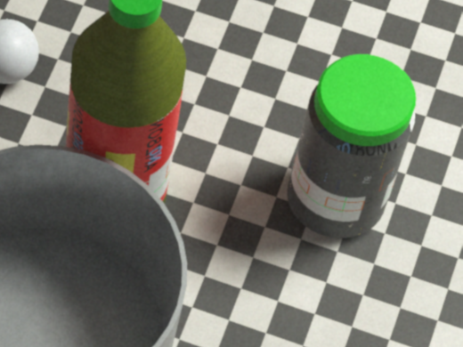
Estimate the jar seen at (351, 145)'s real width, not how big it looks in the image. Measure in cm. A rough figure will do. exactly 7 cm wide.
7 cm
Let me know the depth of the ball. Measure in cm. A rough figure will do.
about 146 cm
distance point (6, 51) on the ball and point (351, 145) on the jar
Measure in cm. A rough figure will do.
about 28 cm
